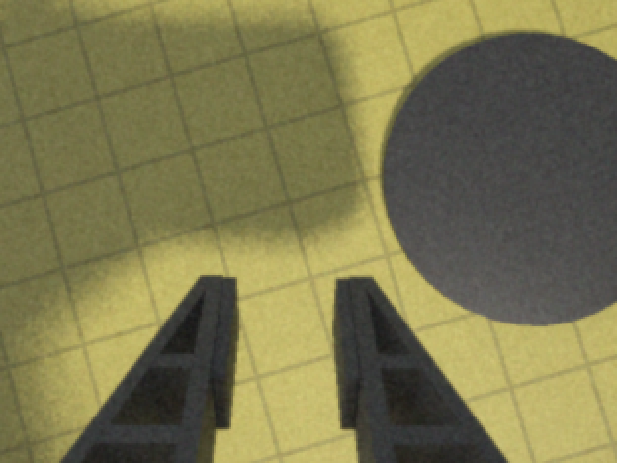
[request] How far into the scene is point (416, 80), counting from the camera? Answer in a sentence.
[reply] I'd estimate 198 mm.
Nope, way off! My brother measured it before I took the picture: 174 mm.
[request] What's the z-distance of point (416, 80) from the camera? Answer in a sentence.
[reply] The camera is 174 mm from point (416, 80).
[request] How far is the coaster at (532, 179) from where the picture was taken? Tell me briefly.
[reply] Depth: 170 mm.
